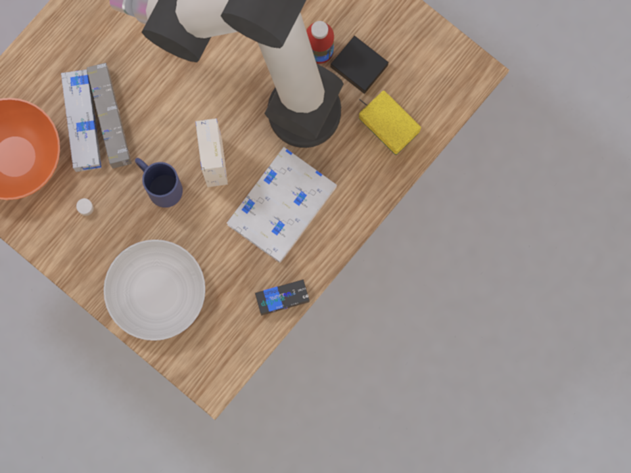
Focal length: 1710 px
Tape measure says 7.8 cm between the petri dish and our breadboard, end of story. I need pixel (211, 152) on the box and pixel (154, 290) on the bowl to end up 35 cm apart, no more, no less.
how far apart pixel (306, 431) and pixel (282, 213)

About 87 cm.

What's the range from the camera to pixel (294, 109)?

Somewhere near 307 cm.

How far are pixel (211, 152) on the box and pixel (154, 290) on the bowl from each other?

Around 30 cm.

